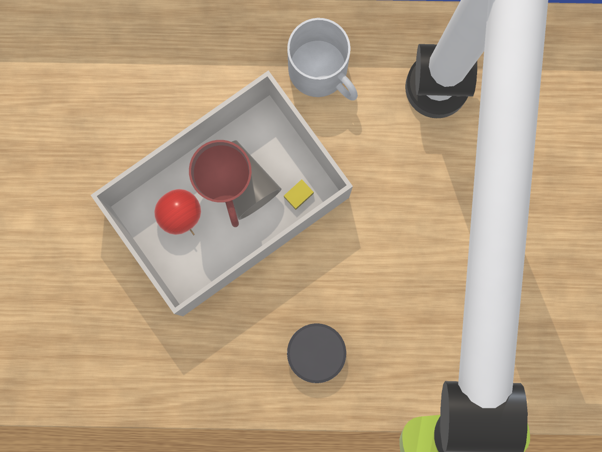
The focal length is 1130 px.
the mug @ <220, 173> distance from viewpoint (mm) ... 1597
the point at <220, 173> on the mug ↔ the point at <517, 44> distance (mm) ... 651
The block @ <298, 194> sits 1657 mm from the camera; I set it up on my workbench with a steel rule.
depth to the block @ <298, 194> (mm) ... 1657
